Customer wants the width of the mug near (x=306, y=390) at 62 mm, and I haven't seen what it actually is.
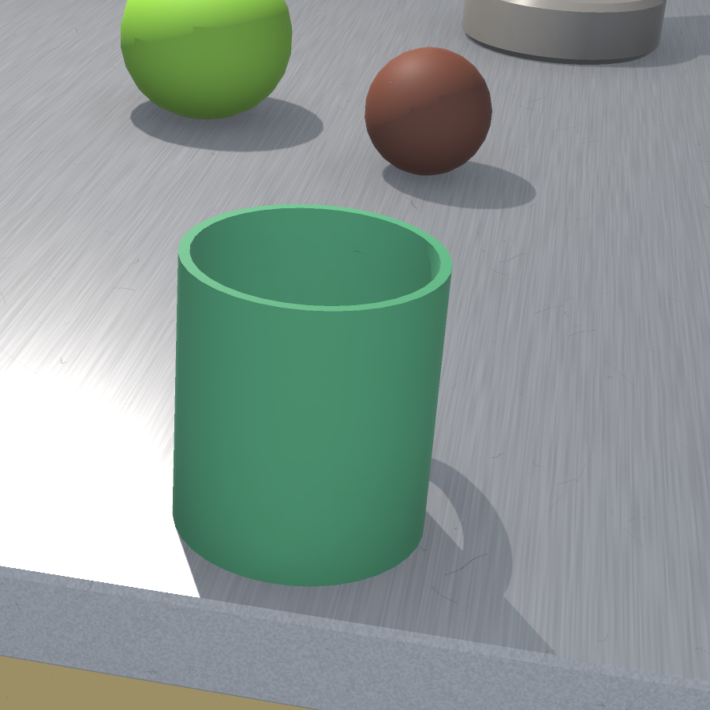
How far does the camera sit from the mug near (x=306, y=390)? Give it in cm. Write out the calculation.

Real size: about 6.9 cm
Opposite edges: (175, 381), (436, 409)
Size in pixels = sqrt((436 - 175)^2 + (409 - 381)^2) = 262 px
Focal length: about 1530 px
Distance = focal length * real size / size in pixels = 1530 * 6.9 / 262 = 40.3 cm
